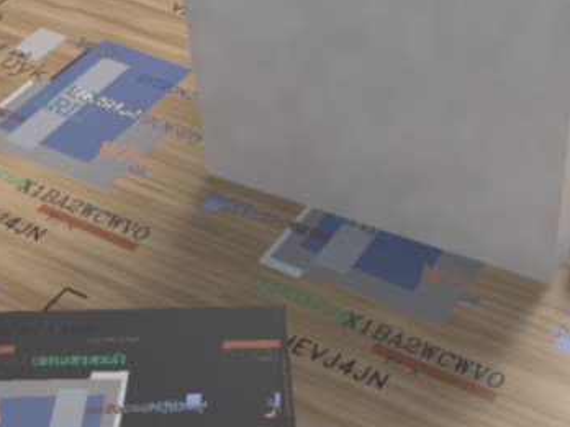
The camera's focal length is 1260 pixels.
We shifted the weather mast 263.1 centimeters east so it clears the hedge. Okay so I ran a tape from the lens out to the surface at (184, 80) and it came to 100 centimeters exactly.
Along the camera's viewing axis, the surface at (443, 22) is 72.1 centimeters out.
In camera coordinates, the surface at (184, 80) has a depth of 100 centimeters.
